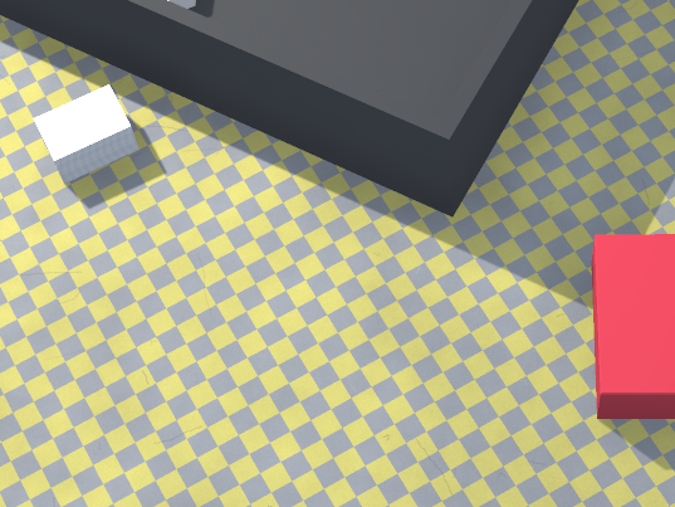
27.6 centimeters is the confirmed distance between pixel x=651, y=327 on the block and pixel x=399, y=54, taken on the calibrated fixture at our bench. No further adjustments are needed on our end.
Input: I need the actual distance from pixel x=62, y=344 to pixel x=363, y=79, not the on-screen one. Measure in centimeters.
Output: 27.1 centimeters.
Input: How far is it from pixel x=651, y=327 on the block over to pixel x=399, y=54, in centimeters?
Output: 27.6 centimeters.
